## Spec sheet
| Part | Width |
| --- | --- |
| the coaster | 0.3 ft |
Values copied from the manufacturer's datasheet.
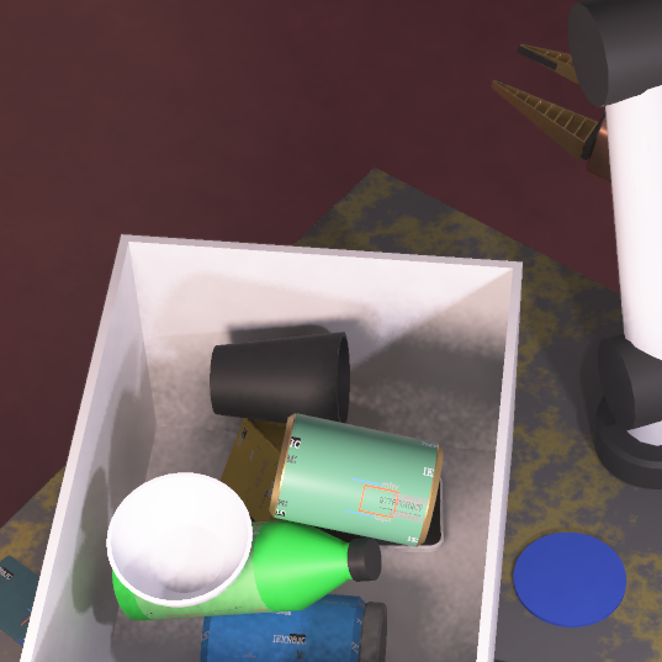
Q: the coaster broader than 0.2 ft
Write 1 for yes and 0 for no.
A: 1
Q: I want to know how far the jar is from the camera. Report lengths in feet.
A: 5.5
